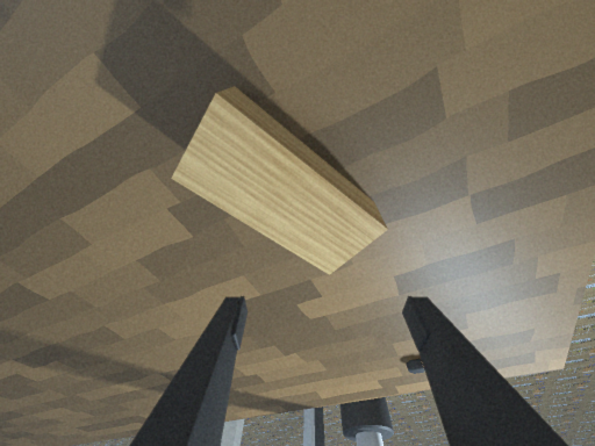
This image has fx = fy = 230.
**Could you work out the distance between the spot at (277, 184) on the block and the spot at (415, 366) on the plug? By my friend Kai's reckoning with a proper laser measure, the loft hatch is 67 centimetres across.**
That's roughly 30 centimetres.

